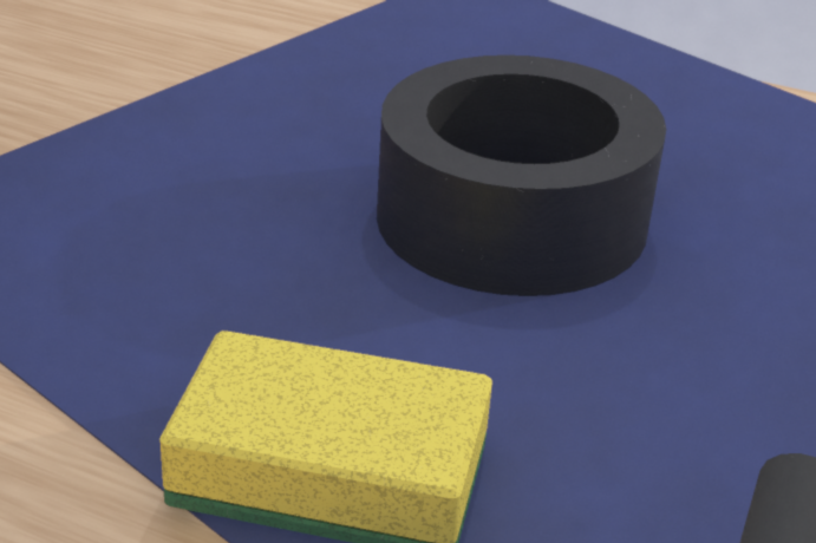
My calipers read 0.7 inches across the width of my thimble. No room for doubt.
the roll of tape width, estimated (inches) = 4.2
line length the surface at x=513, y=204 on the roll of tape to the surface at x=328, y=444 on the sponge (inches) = 5.6
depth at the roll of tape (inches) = 21.4
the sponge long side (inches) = 3.8
